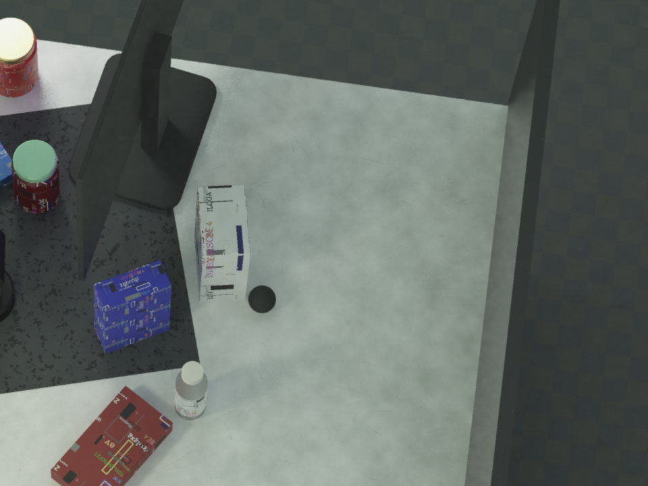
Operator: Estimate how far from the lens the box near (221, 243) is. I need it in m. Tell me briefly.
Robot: Approximately 4.23 m.
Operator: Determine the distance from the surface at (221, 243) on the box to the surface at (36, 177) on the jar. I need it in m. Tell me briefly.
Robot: Looks like 0.29 m.
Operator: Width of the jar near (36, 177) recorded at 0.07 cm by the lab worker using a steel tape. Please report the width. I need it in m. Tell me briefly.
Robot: 0.07 cm can't be right. It looks like about 0.07 m.
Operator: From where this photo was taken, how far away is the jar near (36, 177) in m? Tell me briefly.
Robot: I'd say 4.31 m.
